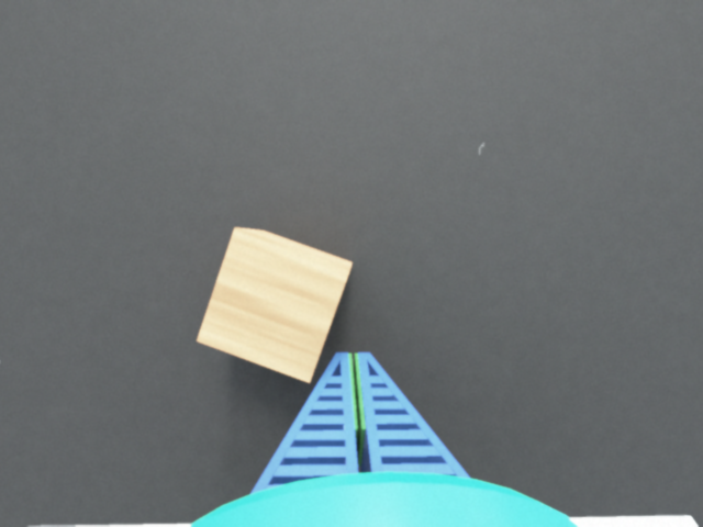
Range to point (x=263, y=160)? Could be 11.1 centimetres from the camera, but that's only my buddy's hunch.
12.7 centimetres.
